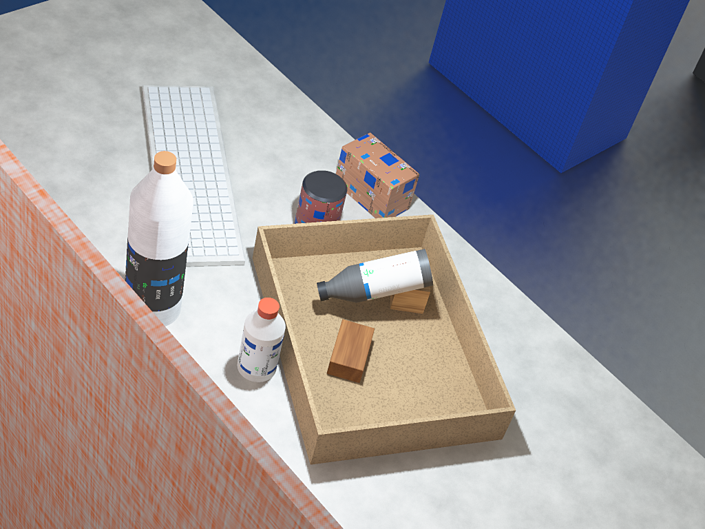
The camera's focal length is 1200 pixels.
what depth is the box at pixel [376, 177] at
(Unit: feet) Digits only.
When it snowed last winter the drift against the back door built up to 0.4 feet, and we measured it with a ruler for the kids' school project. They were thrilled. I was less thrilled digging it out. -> 6.6
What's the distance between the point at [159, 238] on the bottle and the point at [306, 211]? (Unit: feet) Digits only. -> 1.1
